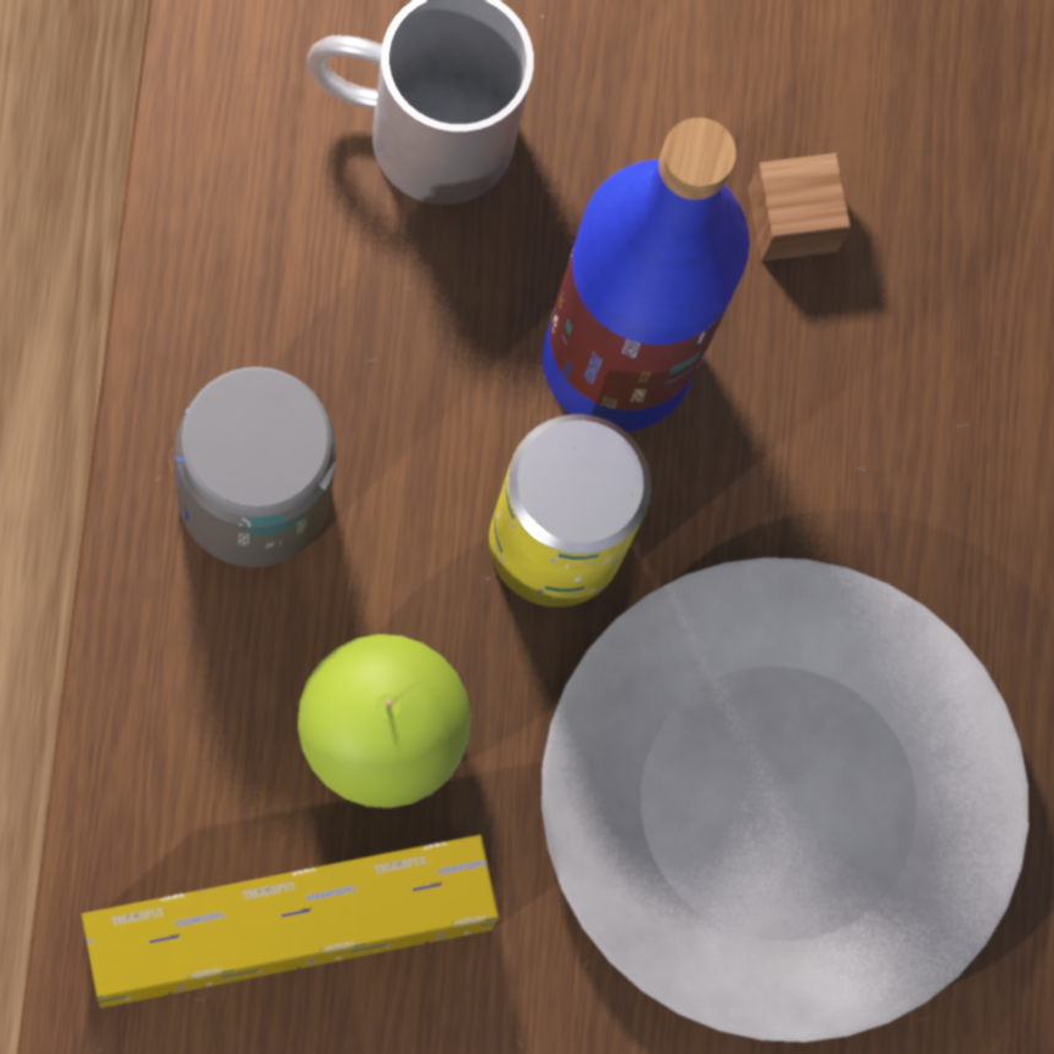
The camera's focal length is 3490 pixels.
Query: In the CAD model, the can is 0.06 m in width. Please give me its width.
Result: 0.06 m.
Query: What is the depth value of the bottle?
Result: 1.45 m.
